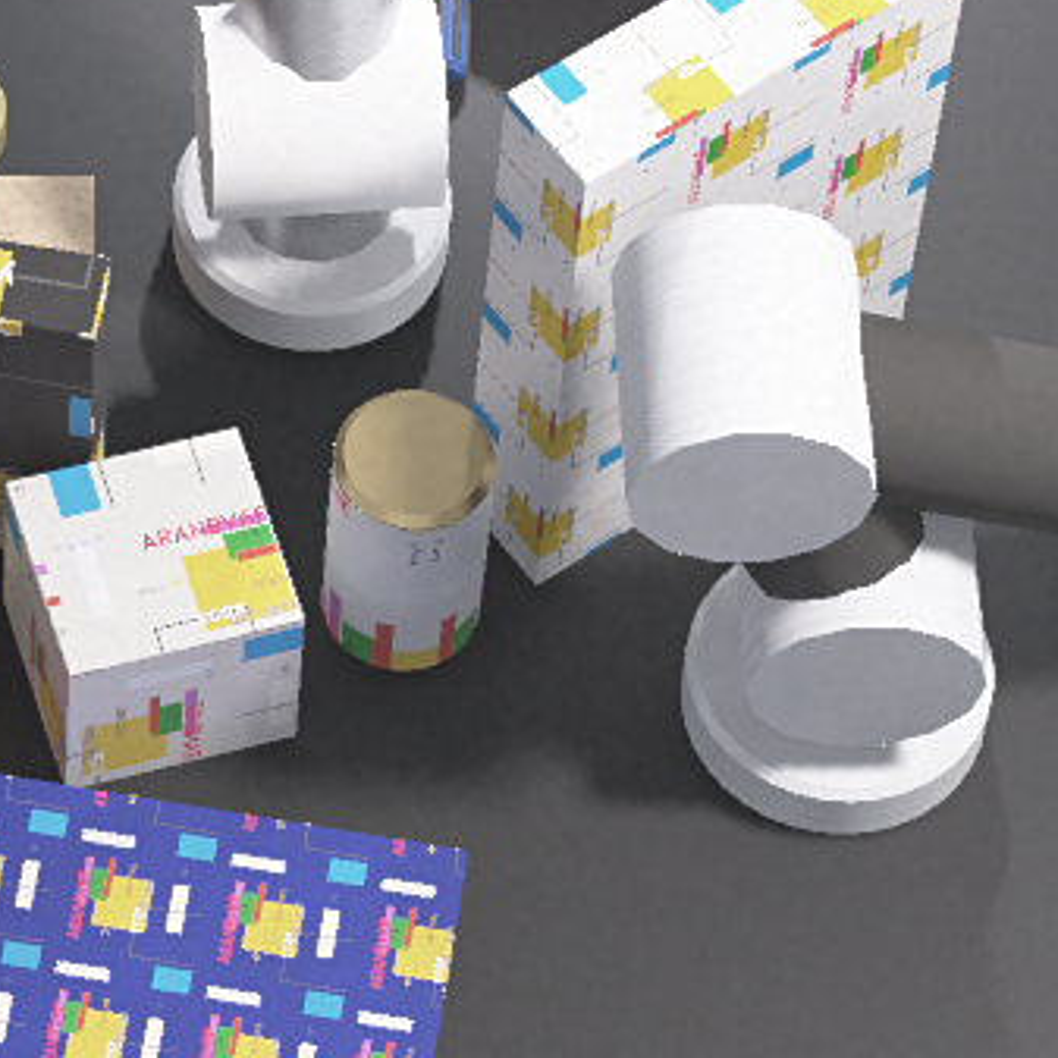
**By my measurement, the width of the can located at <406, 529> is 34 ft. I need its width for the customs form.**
I think there's been a mix-up: it looks like 0.2 ft, not 34 ft.

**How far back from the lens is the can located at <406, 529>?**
10.3 ft.

